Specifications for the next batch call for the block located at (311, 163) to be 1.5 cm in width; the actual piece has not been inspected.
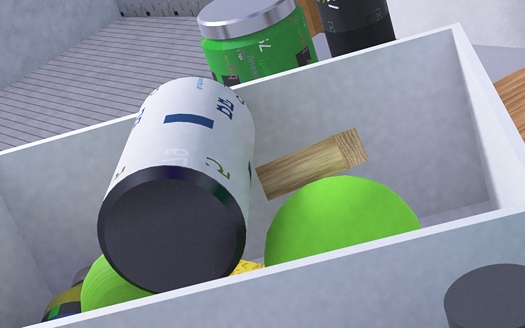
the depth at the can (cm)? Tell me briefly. Depth: 38.1 cm.
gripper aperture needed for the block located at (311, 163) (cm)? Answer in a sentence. My estimate is 1.7 cm.
